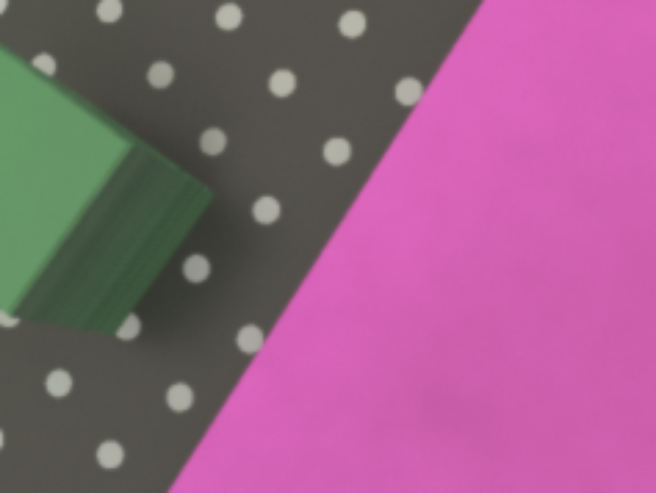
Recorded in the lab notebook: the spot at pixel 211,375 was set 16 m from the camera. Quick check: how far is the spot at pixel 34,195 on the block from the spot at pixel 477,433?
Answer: roughly 7.5 cm
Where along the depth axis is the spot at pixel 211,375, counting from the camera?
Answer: I think there's been a mix-up: it looks like 15.8 cm, not 16 m.
